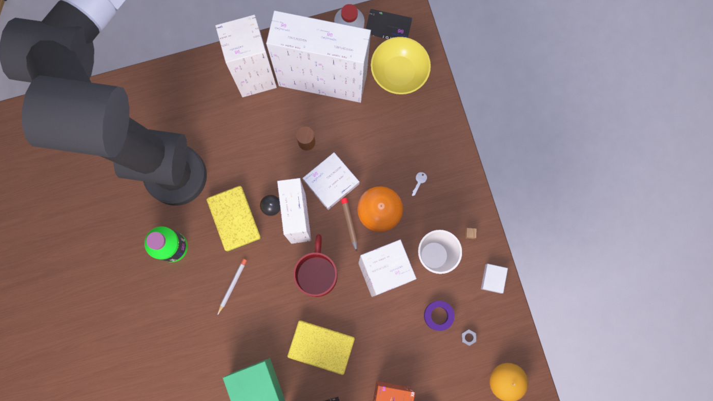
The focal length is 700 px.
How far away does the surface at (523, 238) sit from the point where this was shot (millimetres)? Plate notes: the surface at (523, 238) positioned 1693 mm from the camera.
In camera coordinates, the surface at (523, 238) has a depth of 1693 mm.
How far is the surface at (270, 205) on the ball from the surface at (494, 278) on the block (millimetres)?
A straight line from the surface at (270, 205) on the ball to the surface at (494, 278) on the block would be 373 mm long.
